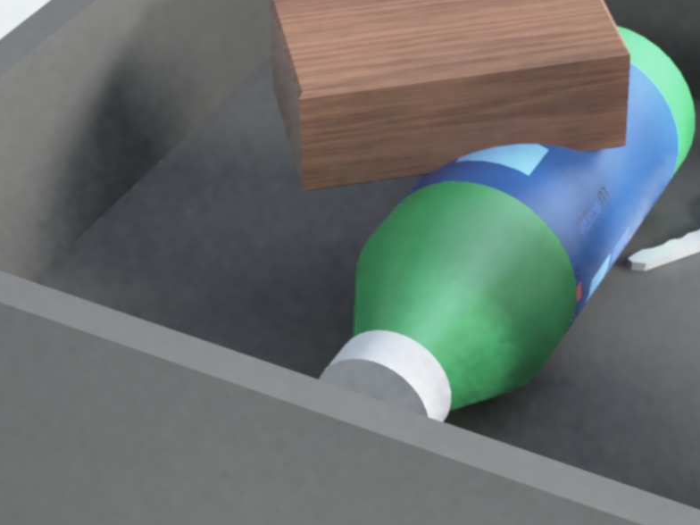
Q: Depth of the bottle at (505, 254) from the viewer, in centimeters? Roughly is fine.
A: 58
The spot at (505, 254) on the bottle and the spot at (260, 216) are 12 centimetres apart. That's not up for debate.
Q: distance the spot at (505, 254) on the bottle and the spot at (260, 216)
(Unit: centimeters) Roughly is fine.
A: 12
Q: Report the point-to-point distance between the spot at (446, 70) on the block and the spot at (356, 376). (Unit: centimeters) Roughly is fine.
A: 9
